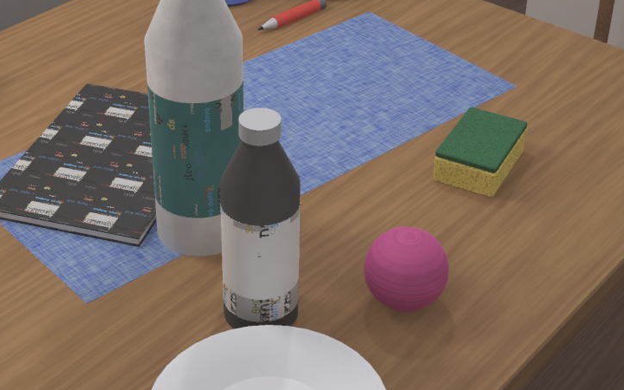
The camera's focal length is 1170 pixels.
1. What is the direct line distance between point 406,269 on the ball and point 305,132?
~28.9 cm
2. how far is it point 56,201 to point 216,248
~15.5 cm
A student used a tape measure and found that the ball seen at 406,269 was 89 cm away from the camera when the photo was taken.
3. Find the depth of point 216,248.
~98.3 cm
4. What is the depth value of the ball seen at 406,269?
89 cm
